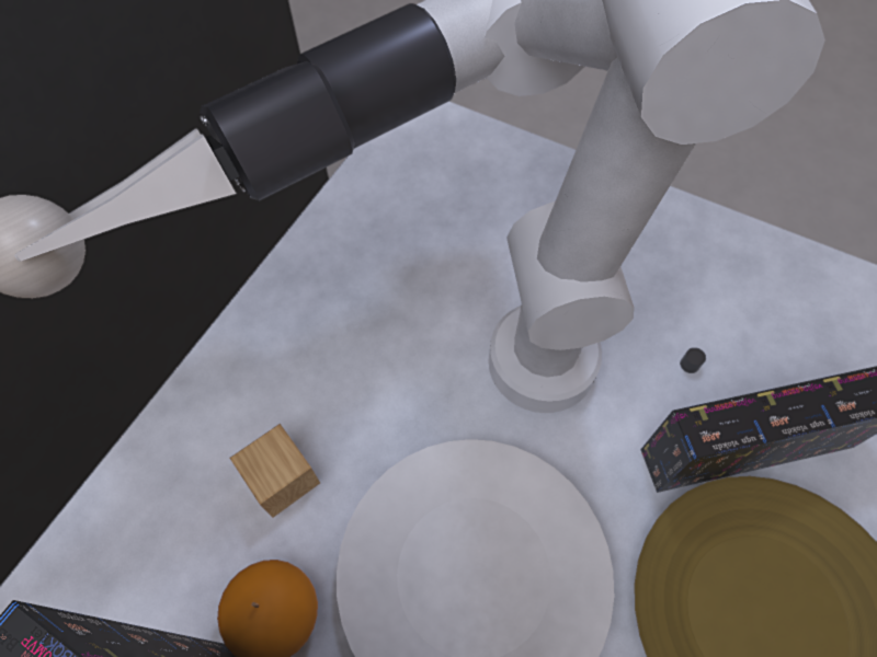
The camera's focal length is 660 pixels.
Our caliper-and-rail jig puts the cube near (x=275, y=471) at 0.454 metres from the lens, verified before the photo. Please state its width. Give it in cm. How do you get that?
Distance ≈ 45.4 cm (your figure)
Edges: (250, 488), (300, 453)
Size in pixels = √((300 − 250)² + (488 − 453)²) = 61 px
Physical size = distance × size in pixels ÷ focal length = 45.4 × 61 ÷ 660 = 4.2 cm
